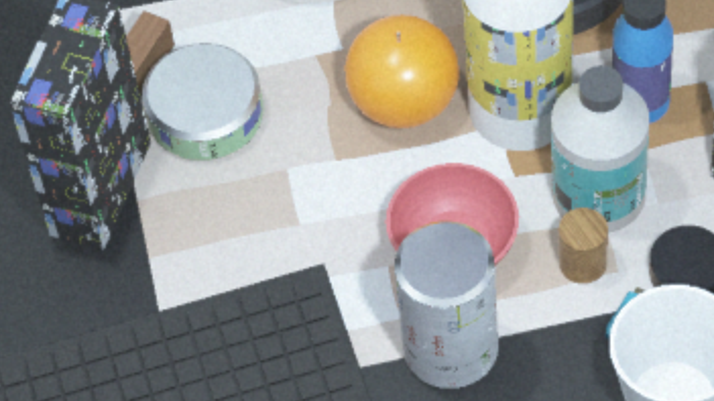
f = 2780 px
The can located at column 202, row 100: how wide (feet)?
0.3 ft.
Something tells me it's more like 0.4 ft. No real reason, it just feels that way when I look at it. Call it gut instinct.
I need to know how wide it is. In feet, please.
0.3 ft.
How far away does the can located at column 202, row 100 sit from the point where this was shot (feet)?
6.6 ft.
